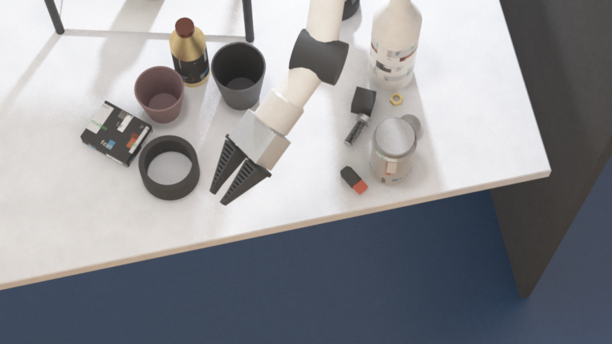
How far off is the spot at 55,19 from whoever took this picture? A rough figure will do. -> 7 feet
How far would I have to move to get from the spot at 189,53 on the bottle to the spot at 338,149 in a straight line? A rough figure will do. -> 1 foot
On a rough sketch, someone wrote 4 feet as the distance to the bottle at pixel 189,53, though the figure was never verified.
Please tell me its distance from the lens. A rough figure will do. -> 7 feet
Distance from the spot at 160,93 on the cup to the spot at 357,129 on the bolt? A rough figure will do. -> 1 foot
